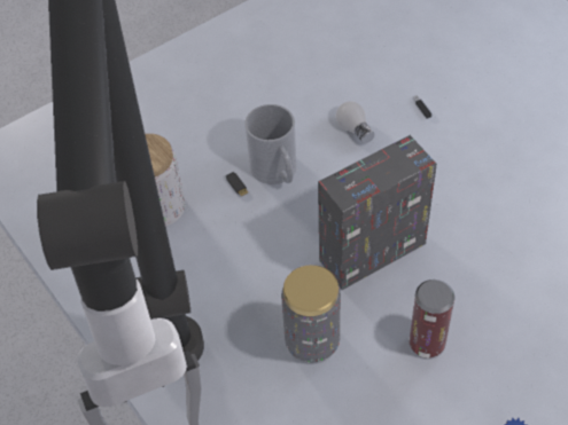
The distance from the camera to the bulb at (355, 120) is 5.2 feet.
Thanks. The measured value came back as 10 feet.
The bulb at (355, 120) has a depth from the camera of 10 feet.
